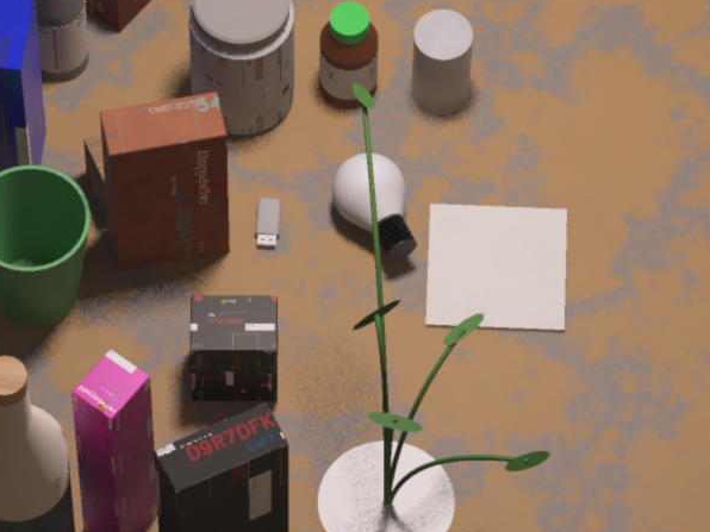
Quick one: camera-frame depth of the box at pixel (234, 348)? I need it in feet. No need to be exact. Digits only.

12

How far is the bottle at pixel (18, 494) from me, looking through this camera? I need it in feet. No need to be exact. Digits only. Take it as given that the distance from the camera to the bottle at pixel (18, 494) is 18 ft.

18

